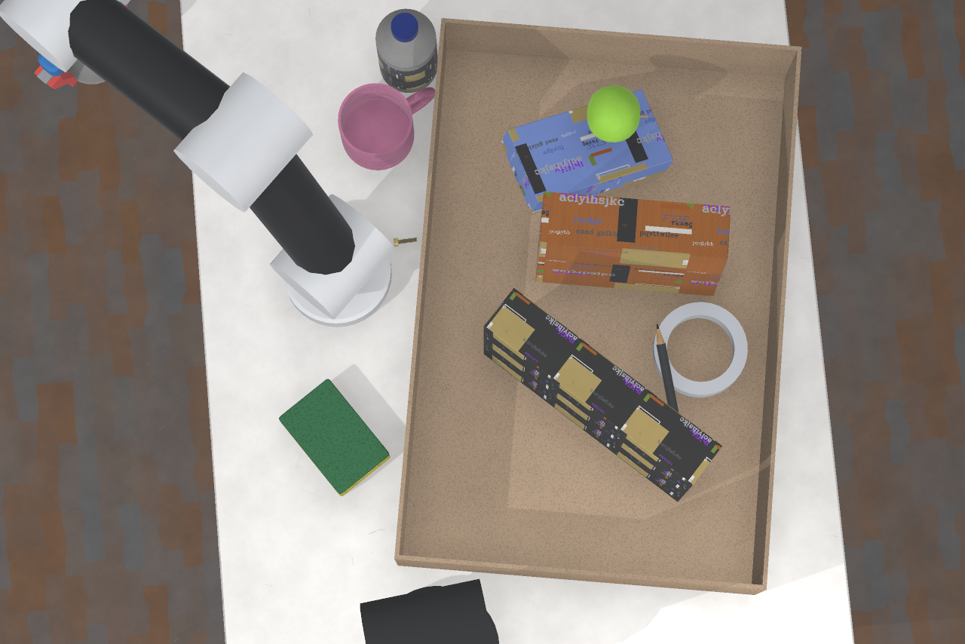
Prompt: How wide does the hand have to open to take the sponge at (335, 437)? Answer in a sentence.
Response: I'd say 7 cm.

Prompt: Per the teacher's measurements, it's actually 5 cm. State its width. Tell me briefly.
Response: Using the given value, 5 cm.

